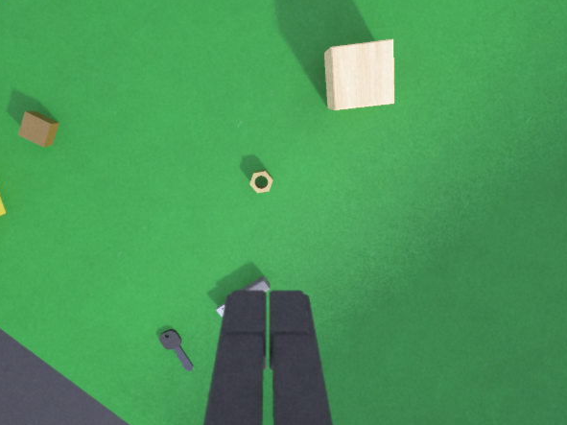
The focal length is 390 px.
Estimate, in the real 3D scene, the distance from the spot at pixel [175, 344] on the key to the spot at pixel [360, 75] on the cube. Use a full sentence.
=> Measured in 3D, the distance from the spot at pixel [175, 344] on the key to the spot at pixel [360, 75] on the cube is 27.4 cm.
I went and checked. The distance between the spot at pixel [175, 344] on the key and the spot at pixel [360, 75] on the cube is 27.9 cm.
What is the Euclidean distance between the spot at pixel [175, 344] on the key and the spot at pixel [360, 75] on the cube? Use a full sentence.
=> Measured in 3D, the distance from the spot at pixel [175, 344] on the key to the spot at pixel [360, 75] on the cube is 27.9 cm.
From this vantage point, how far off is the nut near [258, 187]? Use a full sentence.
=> Relative to the camera, the nut near [258, 187] sits at a depth of 30.7 cm.
